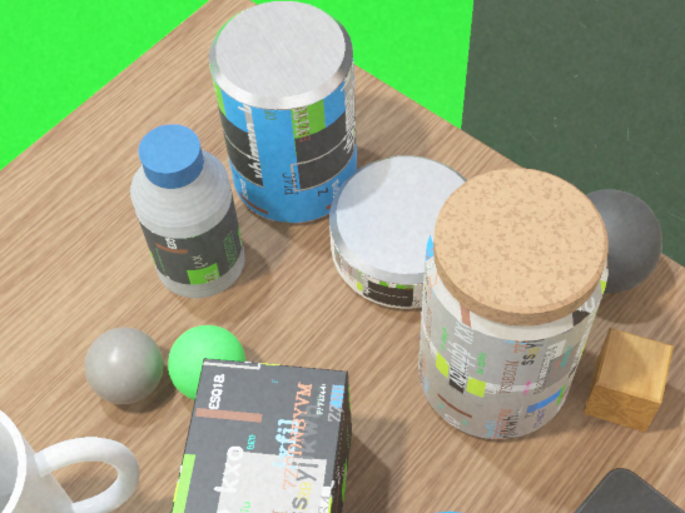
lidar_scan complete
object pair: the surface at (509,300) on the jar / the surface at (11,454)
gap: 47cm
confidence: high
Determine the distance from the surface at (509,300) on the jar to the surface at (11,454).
47cm.
